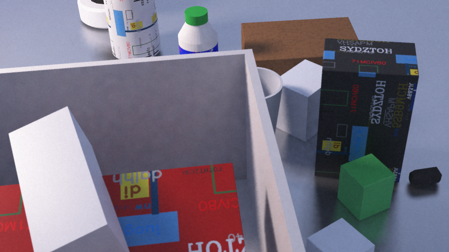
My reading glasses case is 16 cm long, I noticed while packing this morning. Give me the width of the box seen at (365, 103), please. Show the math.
Distance from the camera ≈ 67.0 cm
Edge pixels: (319, 105), (411, 113)
Apparent span = √((411 − 319)² + (113 − 105)²) = 92 px
Focal length ≈ 630 px
Real span = distance from the camera × apparent span / focal length = 67.0 × 92 / 630 = 9.8 cm
